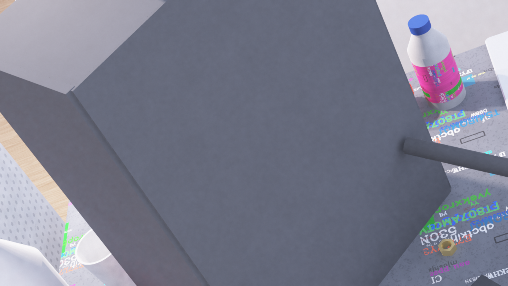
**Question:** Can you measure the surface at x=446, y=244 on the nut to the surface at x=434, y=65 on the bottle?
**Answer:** About 269 mm

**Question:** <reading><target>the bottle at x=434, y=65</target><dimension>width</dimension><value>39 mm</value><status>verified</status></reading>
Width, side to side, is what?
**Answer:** 39 mm

